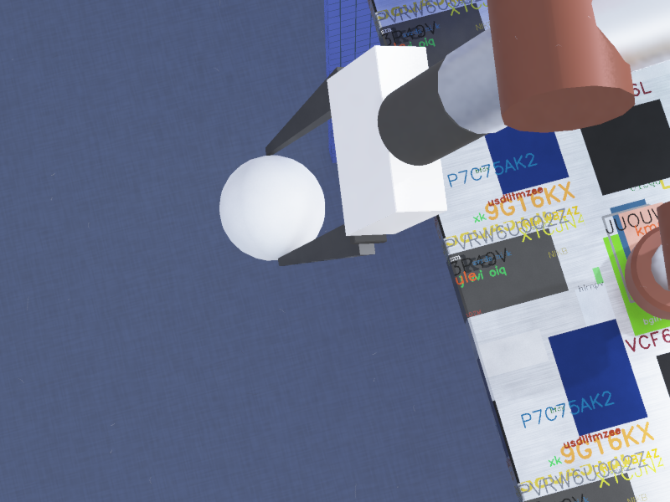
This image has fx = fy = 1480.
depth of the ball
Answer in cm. ~90.2 centimetres
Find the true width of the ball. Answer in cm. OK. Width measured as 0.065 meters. 6.5 centimetres
